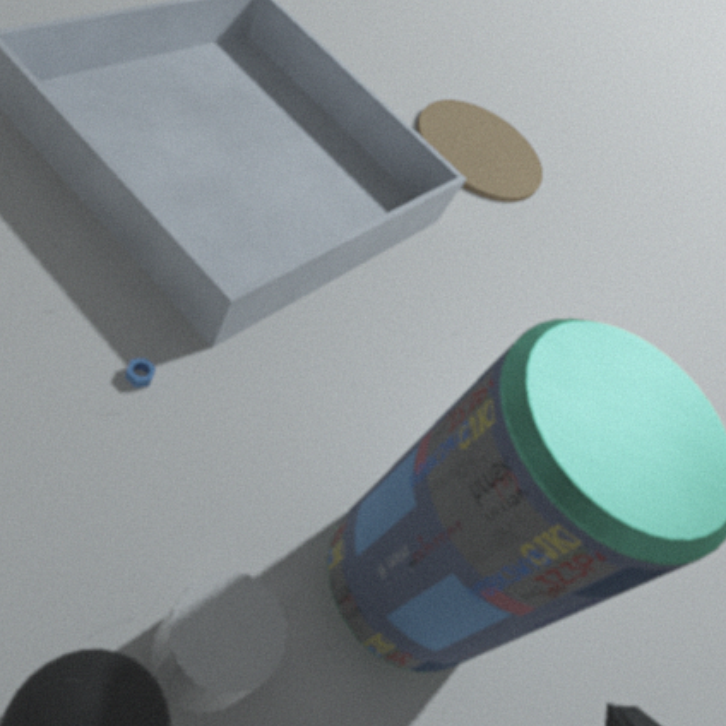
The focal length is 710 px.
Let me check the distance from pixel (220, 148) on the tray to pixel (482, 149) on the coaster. Approximately 170 millimetres.
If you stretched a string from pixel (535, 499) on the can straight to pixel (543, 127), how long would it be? My estimate is 393 millimetres.
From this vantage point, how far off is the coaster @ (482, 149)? About 440 millimetres.
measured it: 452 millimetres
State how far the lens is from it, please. Using the given value, 452 millimetres.
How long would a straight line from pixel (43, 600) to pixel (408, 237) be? 250 millimetres
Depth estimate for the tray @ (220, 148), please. It's 359 millimetres away.
